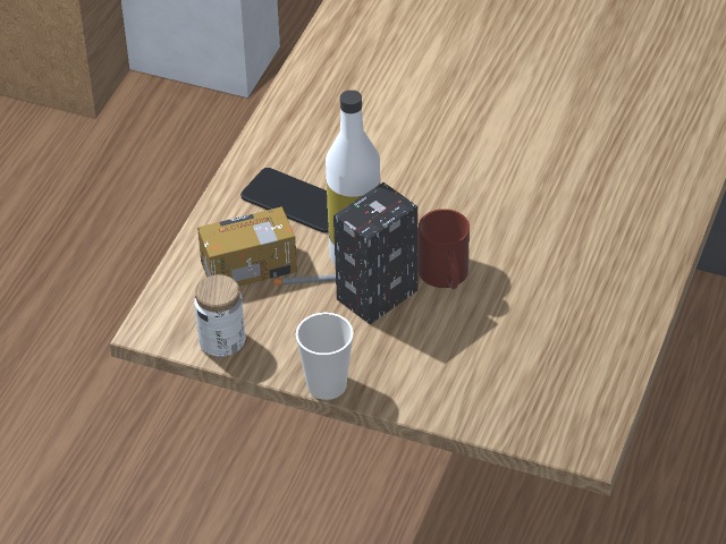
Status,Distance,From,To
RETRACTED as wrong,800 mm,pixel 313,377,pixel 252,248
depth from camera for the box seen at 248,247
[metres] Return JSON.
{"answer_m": 3}
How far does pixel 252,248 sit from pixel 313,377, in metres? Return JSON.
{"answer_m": 0.24}
